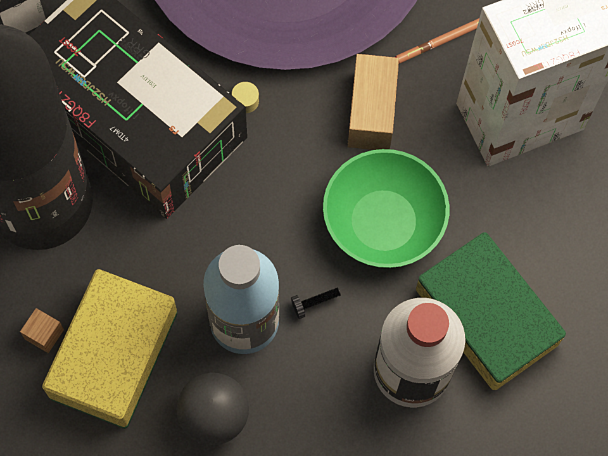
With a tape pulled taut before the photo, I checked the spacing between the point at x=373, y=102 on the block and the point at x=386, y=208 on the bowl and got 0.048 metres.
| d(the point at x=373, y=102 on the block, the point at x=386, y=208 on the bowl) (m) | 0.048 |
